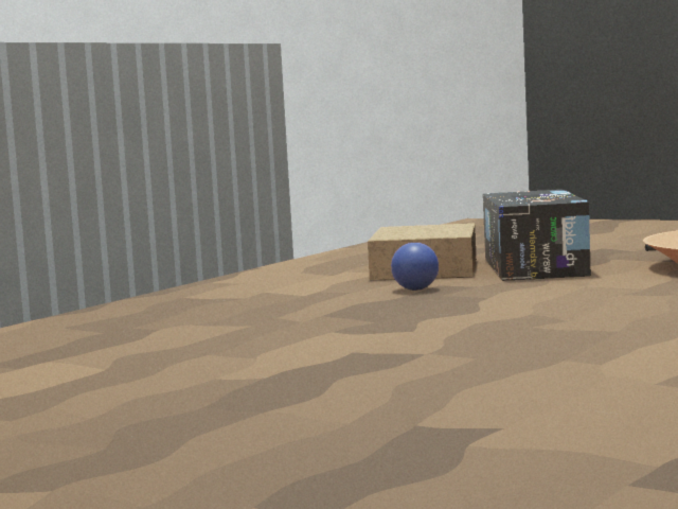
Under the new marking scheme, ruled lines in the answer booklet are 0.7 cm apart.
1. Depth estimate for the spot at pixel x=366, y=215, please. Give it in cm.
About 405.8 cm
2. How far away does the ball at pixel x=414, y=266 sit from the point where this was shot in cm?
About 100.7 cm
